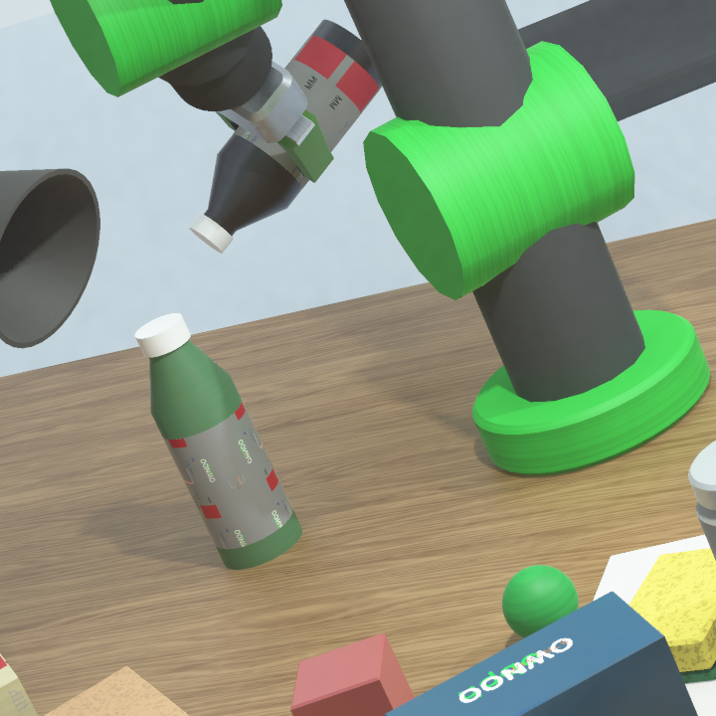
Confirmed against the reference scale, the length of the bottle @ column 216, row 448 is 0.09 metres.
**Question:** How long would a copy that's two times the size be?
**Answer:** 0.18 metres.

